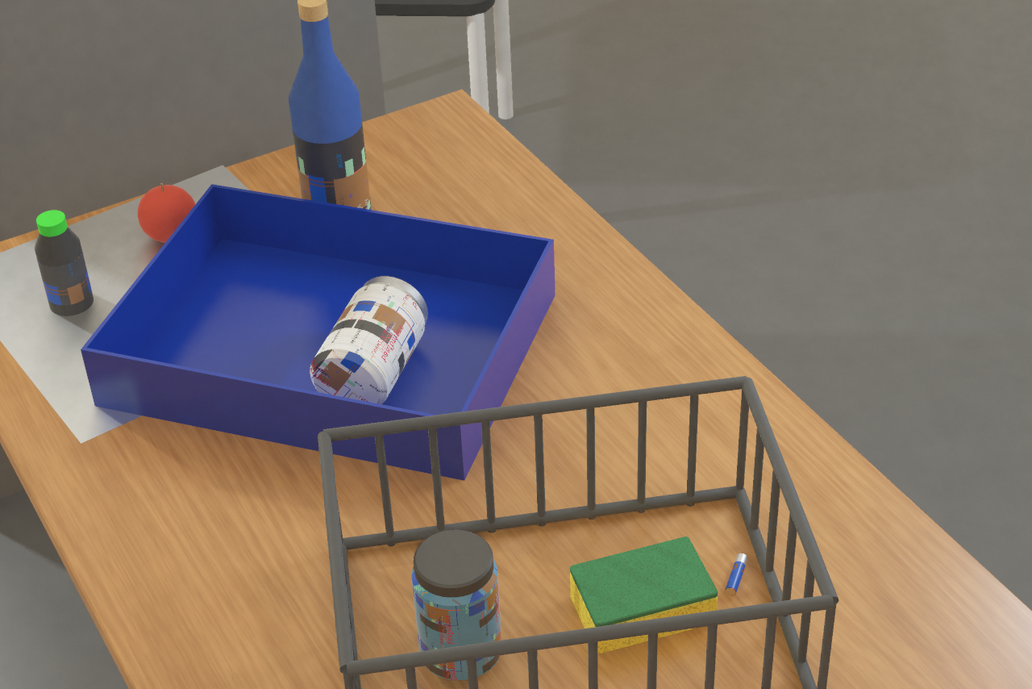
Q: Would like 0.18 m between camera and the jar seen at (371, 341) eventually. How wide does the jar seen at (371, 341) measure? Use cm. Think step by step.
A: Distance from the camera ≈ 175.0 cm
Edges: (336, 322), (407, 362)
Apparent size = √((407 - 336)² + (362 - 322)²) = 81 px
Focal length ≈ 1750 px
Real size = distance from the camera × apparent size / focal length = 175.0 × 81 / 1750 = 8.1 cm
